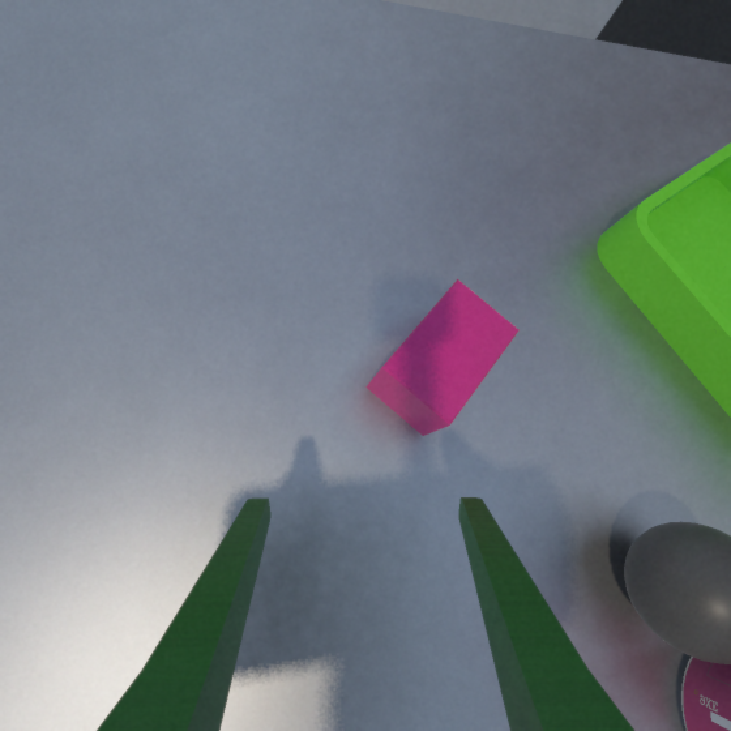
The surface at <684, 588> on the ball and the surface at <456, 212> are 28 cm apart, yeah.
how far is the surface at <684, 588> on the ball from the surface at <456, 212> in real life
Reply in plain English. From the surface at <684, 588> on the ball to the surface at <456, 212> it is 28 cm.
